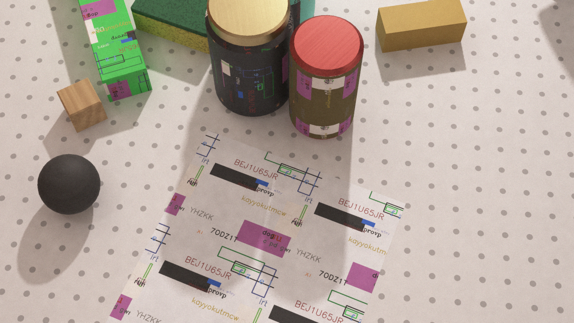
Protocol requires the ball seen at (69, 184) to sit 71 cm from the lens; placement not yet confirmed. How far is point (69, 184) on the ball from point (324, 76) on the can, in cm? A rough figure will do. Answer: 25
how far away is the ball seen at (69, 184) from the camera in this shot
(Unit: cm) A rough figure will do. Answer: 69
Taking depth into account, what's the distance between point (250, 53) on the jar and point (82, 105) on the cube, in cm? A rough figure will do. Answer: 19
